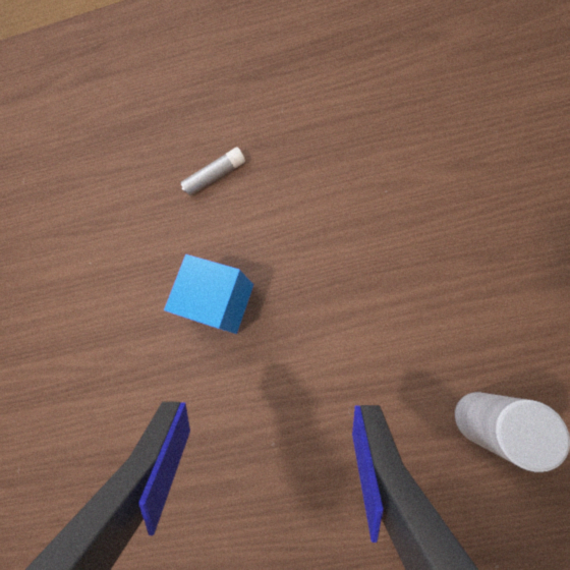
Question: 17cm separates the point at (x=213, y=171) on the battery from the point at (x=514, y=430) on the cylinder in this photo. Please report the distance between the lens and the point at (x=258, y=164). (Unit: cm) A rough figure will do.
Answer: 19

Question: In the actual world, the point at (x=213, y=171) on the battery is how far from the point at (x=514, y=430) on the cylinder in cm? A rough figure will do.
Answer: 17

